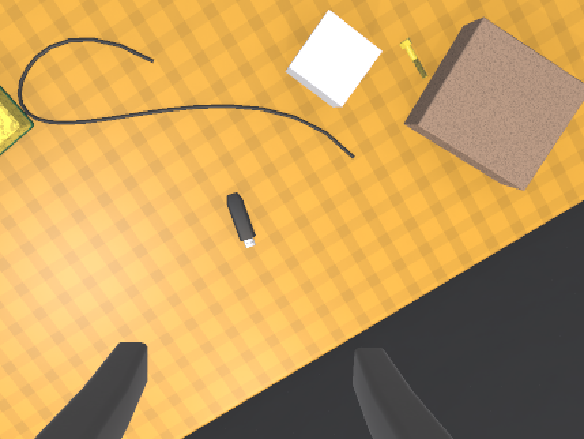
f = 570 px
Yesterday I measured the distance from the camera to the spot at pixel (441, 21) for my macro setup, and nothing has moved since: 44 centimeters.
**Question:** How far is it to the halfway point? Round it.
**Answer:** 22 centimeters

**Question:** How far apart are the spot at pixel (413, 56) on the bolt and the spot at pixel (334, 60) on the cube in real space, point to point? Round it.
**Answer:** 8 centimeters

